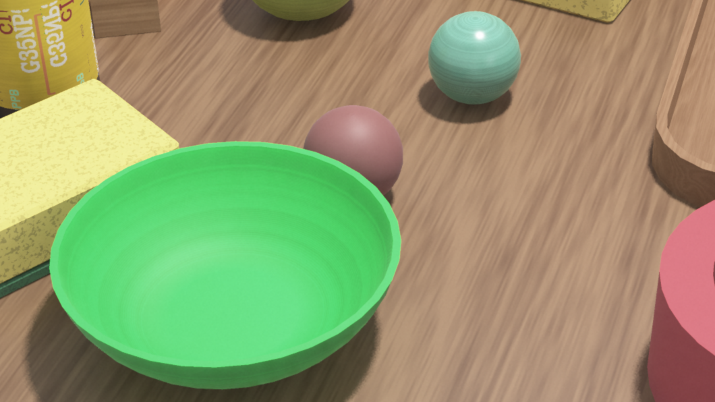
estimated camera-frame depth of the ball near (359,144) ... 643 mm
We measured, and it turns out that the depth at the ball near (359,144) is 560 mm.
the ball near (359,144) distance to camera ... 560 mm
